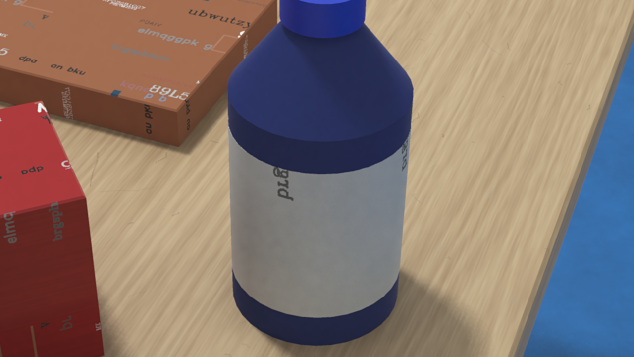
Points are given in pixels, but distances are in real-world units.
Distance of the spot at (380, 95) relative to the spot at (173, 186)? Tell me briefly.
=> About 15.9 cm apart.
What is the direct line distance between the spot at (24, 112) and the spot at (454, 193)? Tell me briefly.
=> 19.8 cm or so.
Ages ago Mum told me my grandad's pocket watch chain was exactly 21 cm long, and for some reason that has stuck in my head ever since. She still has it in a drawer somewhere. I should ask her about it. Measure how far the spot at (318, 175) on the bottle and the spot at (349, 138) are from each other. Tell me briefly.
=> Approximately 1.8 cm.
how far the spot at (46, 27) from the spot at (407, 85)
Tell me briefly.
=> My estimate is 25.1 cm.
